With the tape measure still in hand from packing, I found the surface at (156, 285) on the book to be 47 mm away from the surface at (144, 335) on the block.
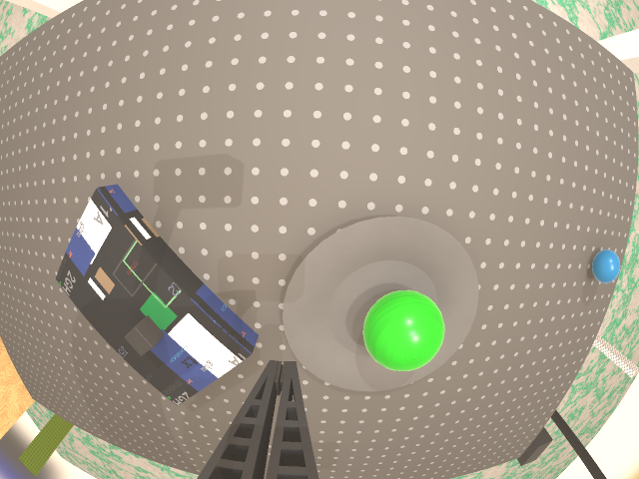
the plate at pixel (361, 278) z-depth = 236 mm.
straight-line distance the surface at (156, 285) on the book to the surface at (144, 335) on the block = 47 mm.
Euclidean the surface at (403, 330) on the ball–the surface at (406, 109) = 172 mm.
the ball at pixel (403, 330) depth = 181 mm.
